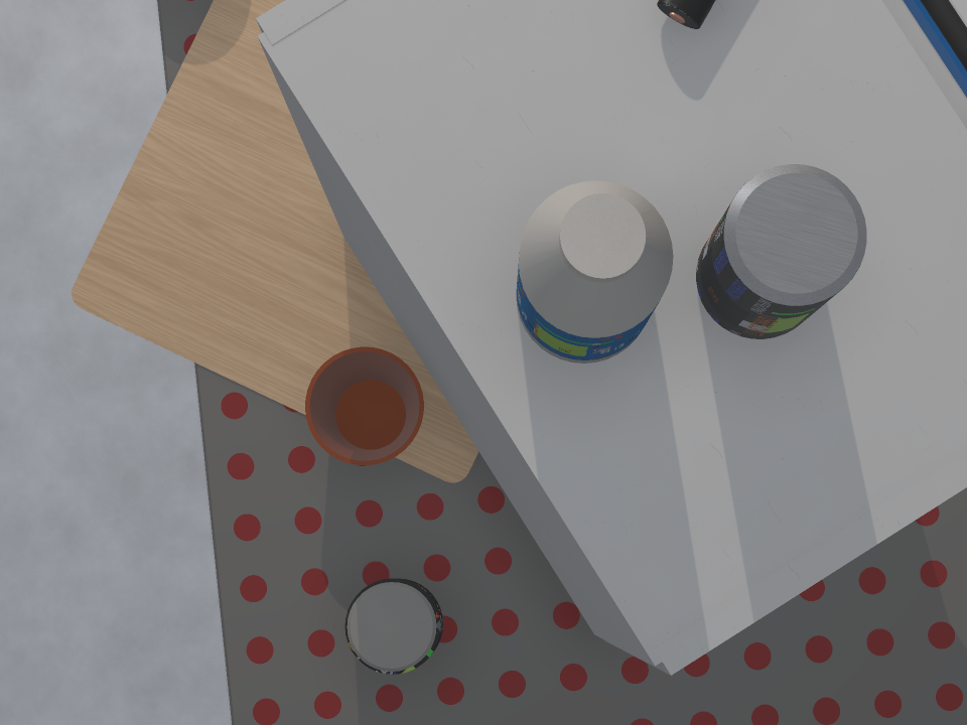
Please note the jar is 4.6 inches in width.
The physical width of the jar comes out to 4.6 inches.
